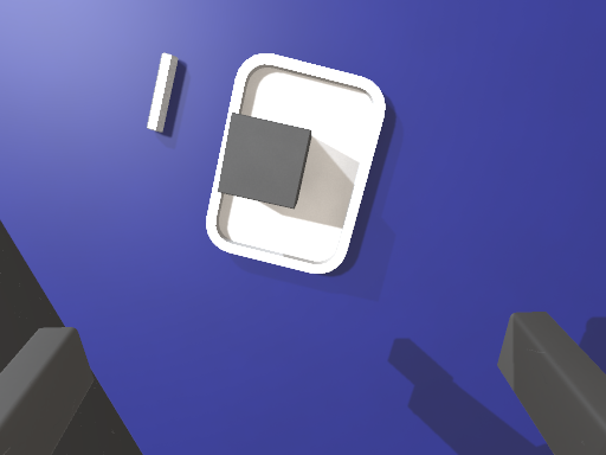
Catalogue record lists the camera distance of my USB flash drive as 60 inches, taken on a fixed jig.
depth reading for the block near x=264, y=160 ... 7.2 inches
